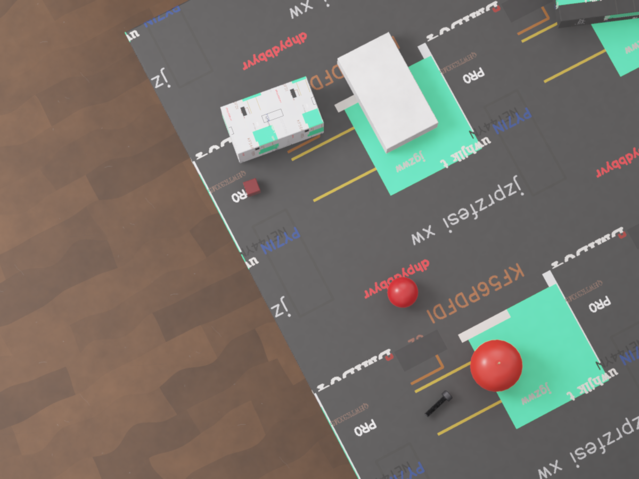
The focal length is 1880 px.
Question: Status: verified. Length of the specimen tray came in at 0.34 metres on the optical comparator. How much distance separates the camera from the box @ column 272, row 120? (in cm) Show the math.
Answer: Physical size ≈ 12.8 cm
Edge pixels: (229, 135), (316, 104)
Apparent size = sqrt((316 - 229)^2 + (135 - 104)^2) = 92 px
Distance = focal length * physical size / apparent size = 1880 * 12.8 / 92 = 261.6 cm
